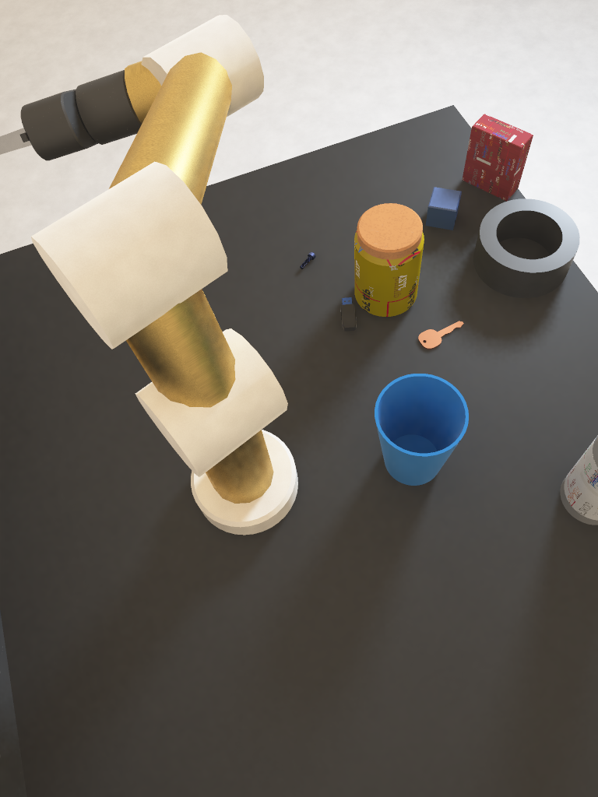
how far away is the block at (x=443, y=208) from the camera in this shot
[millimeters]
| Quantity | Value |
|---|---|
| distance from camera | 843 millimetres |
843 millimetres
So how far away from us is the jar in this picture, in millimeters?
717 millimetres
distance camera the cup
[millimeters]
715 millimetres
